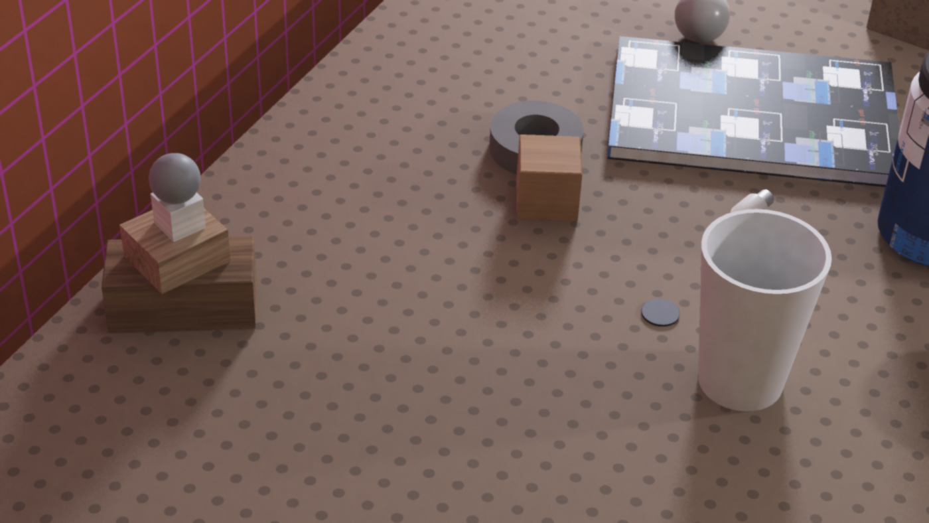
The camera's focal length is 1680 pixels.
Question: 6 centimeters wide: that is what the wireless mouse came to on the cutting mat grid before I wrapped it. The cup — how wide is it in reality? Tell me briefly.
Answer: For the cup, the width is 6 centimeters.

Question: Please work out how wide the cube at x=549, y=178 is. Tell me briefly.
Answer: The width of the cube at x=549, y=178 is 4 centimeters.

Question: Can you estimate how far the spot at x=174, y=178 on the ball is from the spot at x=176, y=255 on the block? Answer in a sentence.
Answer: The distance from the spot at x=176, y=255 on the block to the spot at x=174, y=178 on the ball is 5 centimeters.

